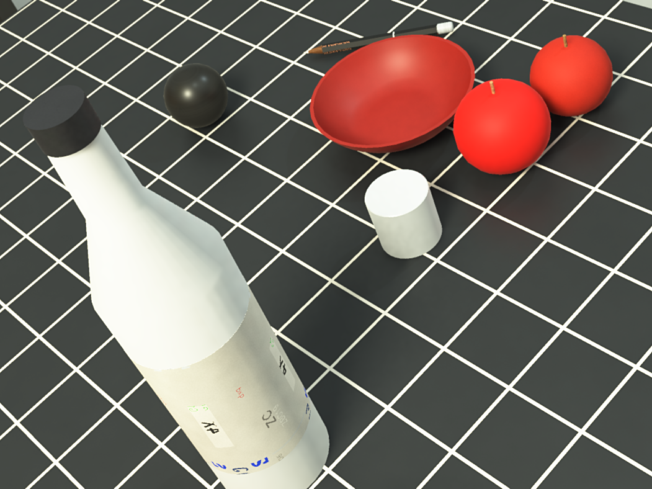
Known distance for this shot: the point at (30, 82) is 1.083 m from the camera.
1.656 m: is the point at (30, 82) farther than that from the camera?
No.
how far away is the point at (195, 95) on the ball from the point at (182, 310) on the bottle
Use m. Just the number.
0.412
